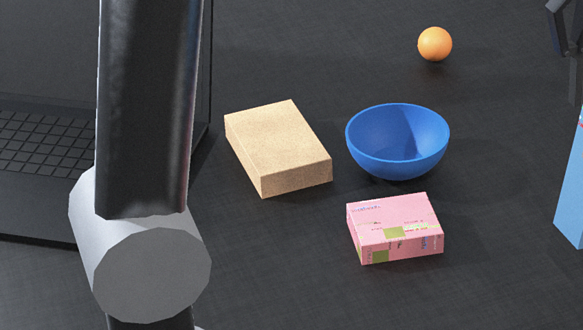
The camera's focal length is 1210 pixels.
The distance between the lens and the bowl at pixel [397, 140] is 137.4 cm.
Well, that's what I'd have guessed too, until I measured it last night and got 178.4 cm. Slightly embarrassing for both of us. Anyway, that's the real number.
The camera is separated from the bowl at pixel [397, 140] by 178.4 cm.
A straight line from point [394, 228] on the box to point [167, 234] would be 46.7 cm long.
